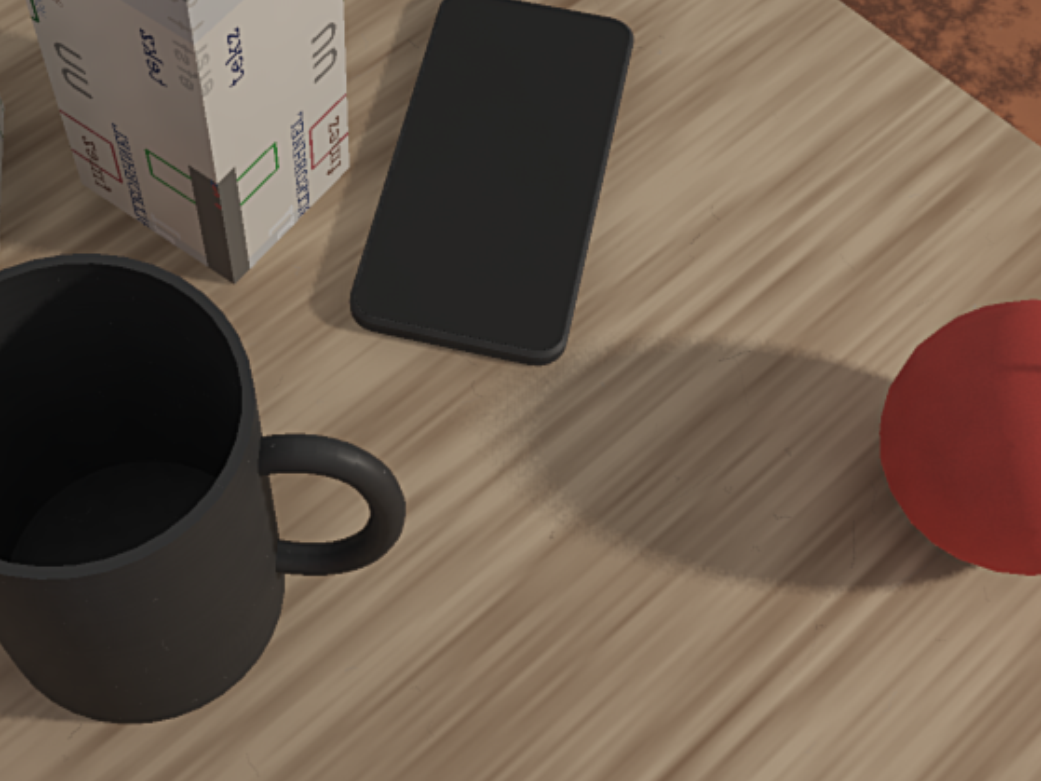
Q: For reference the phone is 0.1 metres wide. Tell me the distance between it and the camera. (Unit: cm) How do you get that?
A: Physical span = 10.0 cm, as given
Edges: (395, 153), (598, 198)
Span in pixels = √((598 − 395)² + (198 − 153)²) = 208 px
Focal length ≈ 1390 px
Depth = focal length × physical span ÷ span in pixels = 1390 × 10.0 ÷ 208 = 66.8 cm
